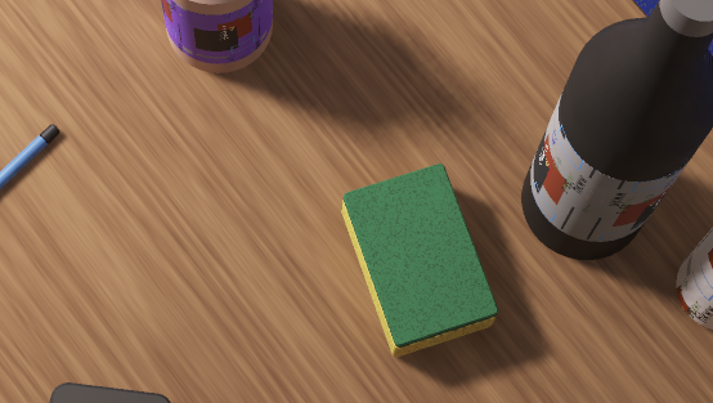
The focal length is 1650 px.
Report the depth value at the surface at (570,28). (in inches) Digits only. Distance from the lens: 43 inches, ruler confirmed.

43

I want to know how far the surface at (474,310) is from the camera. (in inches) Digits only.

39.2

